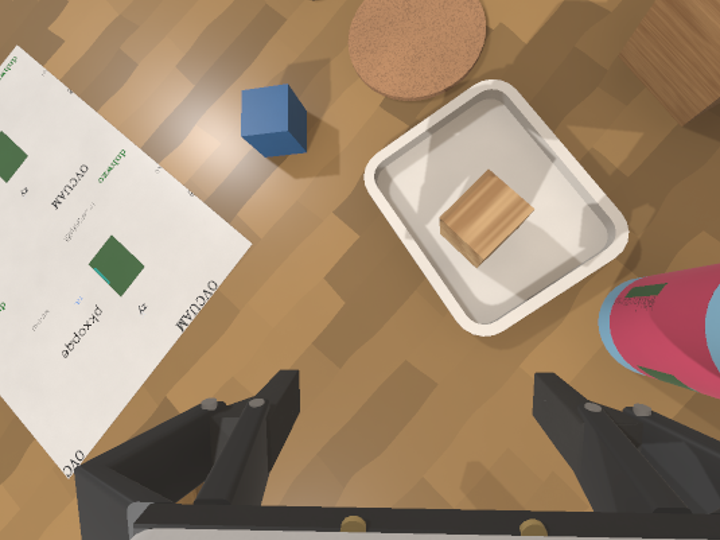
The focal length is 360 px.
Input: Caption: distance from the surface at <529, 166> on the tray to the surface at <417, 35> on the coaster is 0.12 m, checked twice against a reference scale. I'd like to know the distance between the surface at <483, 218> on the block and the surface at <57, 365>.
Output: The distance from the surface at <483, 218> on the block to the surface at <57, 365> is 0.317 m.
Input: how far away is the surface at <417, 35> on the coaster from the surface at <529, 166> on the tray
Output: A string stretched from the surface at <529, 166> on the tray to the surface at <417, 35> on the coaster would measure 0.12 m.
